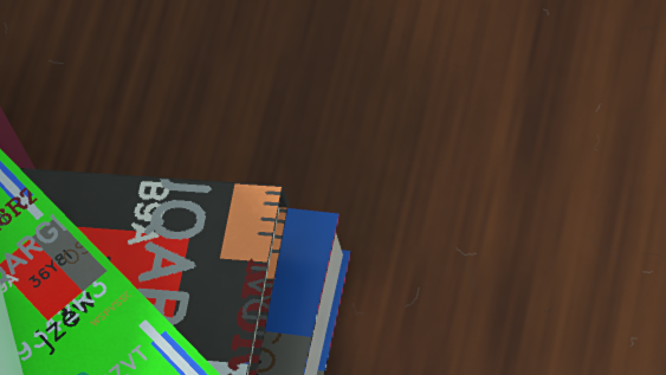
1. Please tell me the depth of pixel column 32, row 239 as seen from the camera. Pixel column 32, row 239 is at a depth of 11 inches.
11 inches
